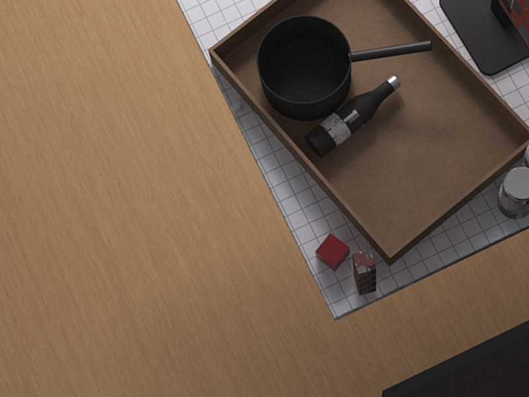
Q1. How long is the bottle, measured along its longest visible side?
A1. ~0.24 m.

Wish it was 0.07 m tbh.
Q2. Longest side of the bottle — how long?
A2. ~0.24 m.

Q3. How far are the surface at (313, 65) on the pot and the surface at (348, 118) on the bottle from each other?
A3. ~0.17 m.

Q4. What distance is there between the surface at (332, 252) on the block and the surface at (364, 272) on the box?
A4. ~0.18 m.

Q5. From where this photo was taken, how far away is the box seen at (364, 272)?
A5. ~2.57 m.

